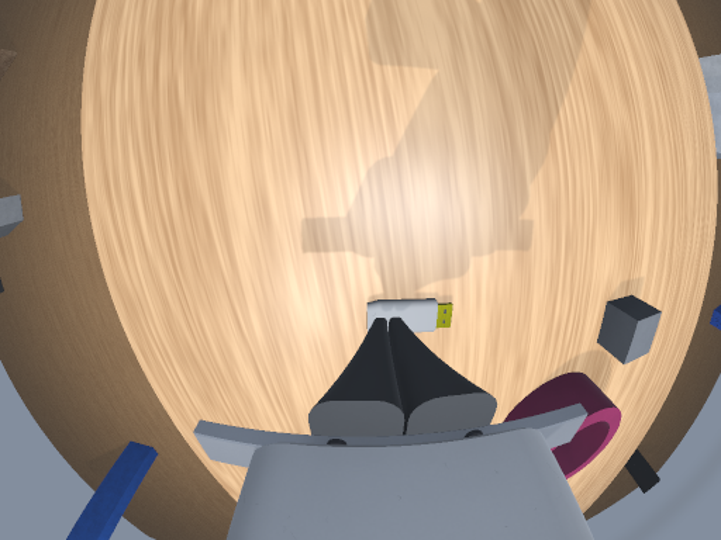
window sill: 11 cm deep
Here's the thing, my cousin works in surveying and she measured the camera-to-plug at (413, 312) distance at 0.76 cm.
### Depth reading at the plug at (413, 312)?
It looks closer to 14.4 cm, so I'd double-check that 0.76 cm.

